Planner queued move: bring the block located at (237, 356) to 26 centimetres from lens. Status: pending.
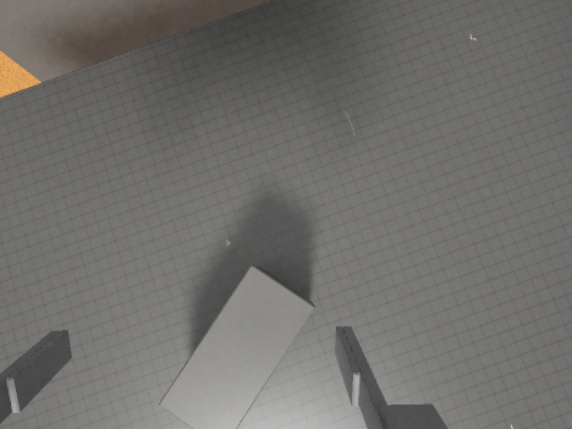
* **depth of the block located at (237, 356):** 19.4 centimetres.
